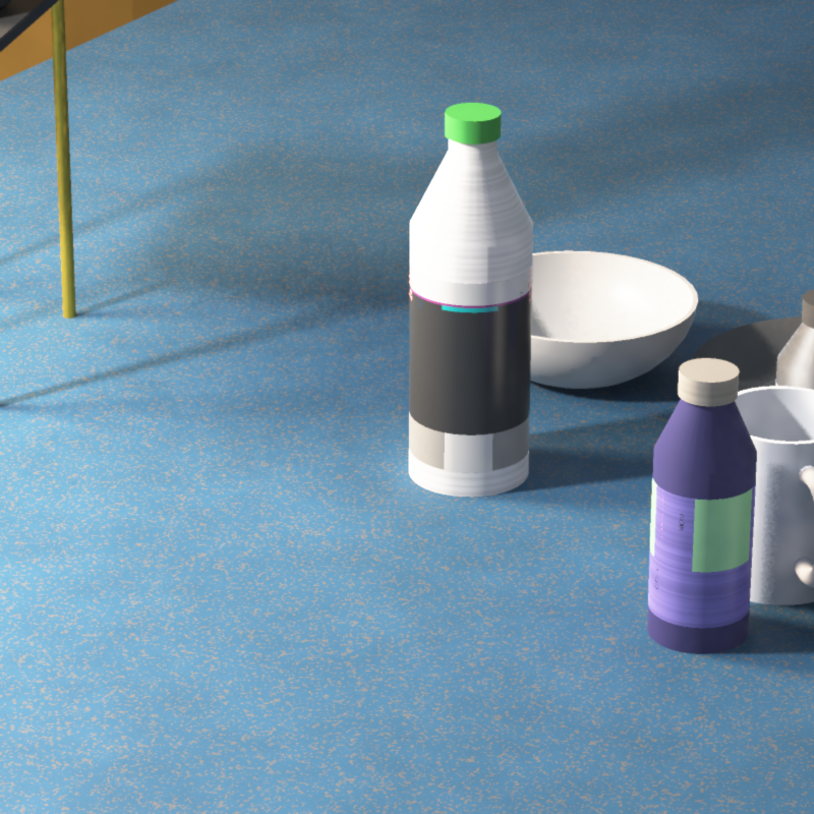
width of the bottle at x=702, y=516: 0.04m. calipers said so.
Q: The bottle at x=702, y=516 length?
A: 0.12m
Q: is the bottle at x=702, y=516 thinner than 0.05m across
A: yes
